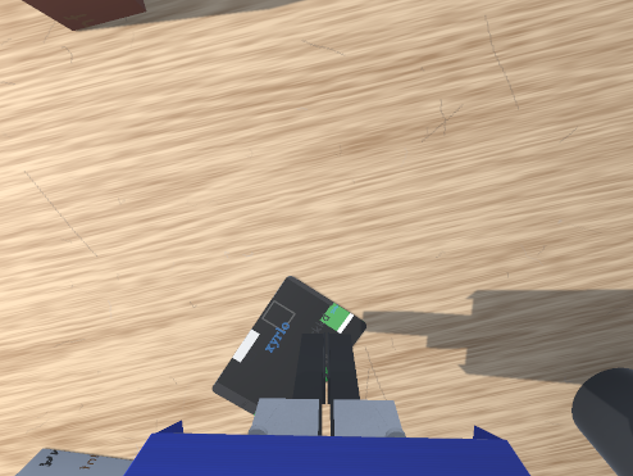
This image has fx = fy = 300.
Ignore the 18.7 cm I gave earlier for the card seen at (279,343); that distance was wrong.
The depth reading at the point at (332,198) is 15.9 cm.
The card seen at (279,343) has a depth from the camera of 17.5 cm.
